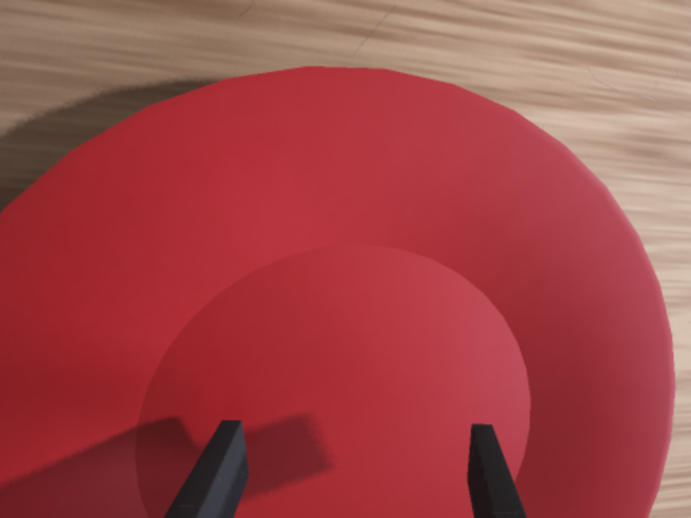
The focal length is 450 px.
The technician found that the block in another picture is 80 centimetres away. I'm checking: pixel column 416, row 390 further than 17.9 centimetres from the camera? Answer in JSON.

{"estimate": false}

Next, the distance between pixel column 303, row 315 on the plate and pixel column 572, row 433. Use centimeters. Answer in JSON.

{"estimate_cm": 10.9}

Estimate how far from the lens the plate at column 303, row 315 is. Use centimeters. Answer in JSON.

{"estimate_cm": 14.3}

